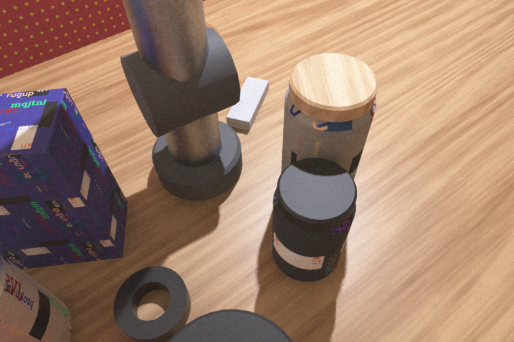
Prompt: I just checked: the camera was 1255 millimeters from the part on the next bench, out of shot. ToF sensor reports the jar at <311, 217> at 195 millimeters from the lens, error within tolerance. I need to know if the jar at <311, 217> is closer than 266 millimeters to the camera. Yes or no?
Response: yes

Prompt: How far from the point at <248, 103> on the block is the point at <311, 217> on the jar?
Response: 180 millimeters

